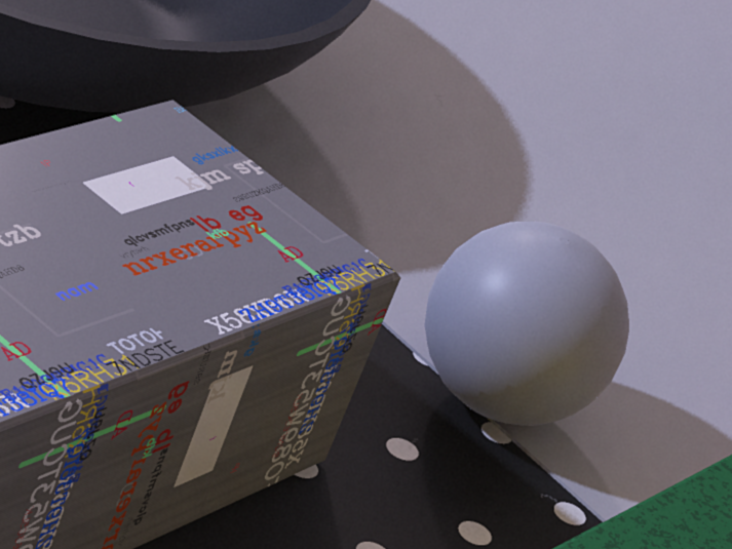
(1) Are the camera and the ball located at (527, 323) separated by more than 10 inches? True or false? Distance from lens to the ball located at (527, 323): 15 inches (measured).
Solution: True.
